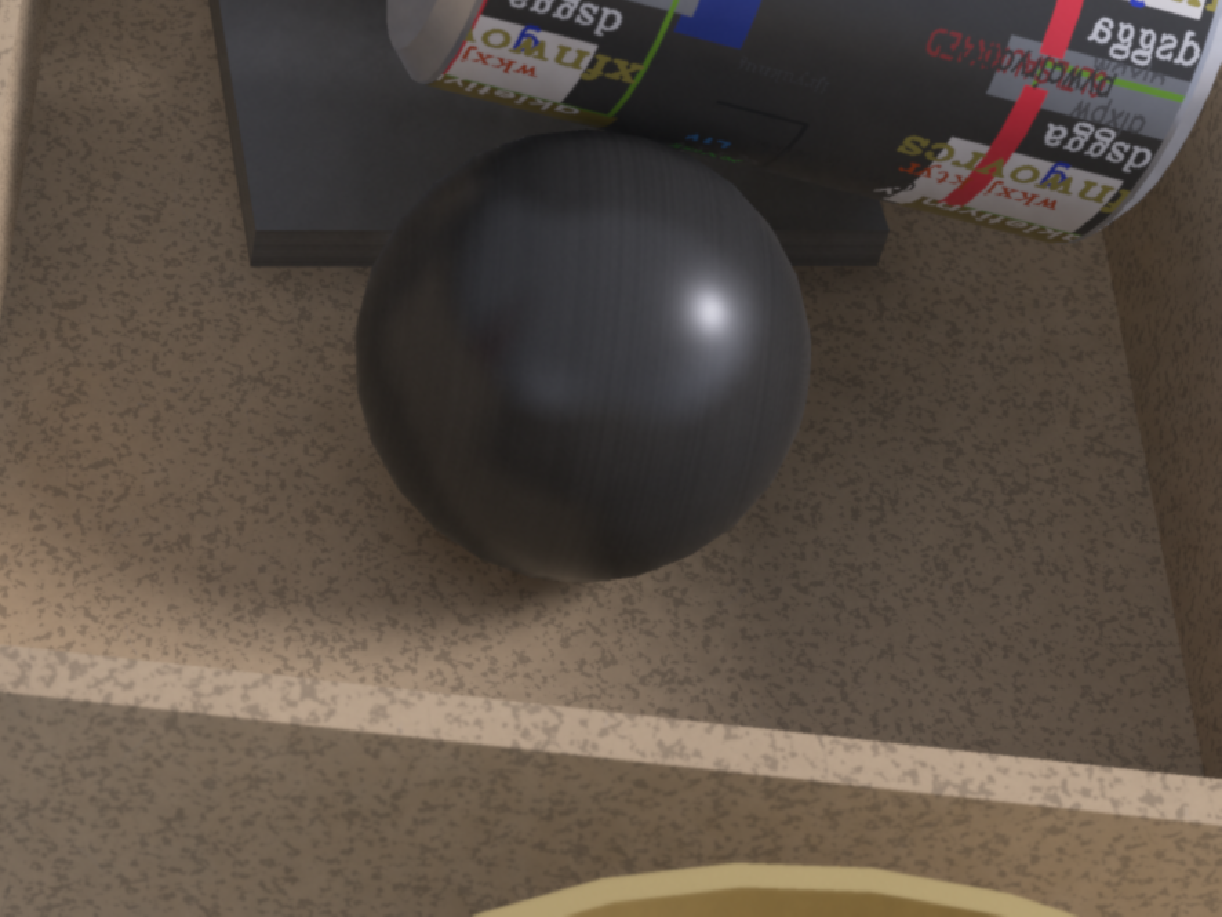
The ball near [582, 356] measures 6.5 centimeters across.
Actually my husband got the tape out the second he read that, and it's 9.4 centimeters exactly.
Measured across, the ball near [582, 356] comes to 9.4 centimeters.
